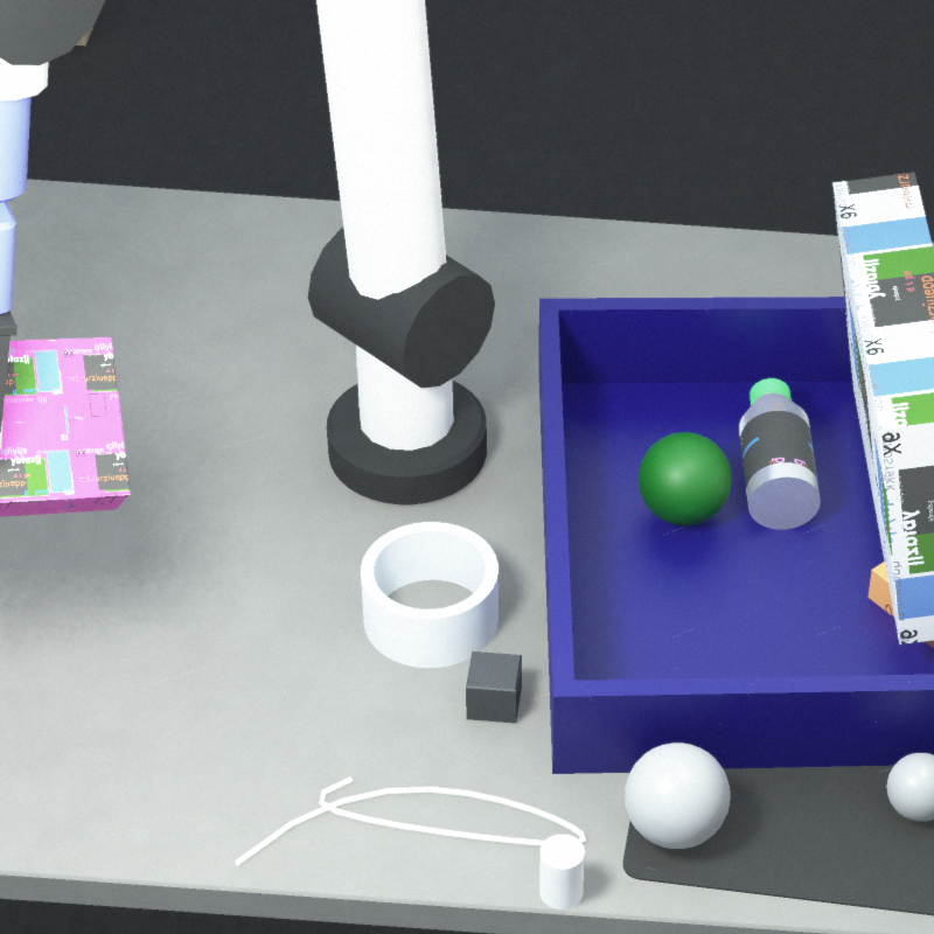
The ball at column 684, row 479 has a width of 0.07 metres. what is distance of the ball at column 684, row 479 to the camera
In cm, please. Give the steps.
True span = 7.0 cm (from the question)
Edge pixels: (652, 446), (717, 511)
Span in the image = √((717 - 652)² + (511 - 446)²) = 92 px
Focal length ≈ 2560 px
Depth = focal length × true span / span in the image = 2560 × 7.0 / 92 = 194.8 cm
